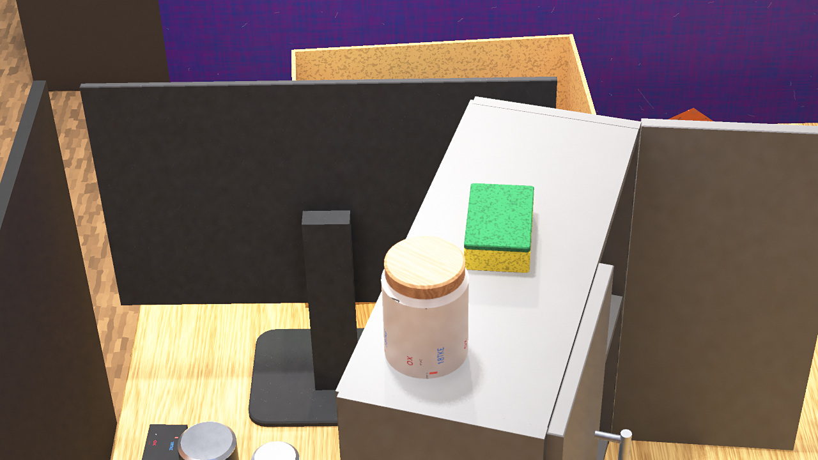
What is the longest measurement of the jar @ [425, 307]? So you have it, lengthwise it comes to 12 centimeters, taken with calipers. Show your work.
True size ~ 12.0 cm (as stated)
No estimate is needed, so the answer is 12.0 cm.
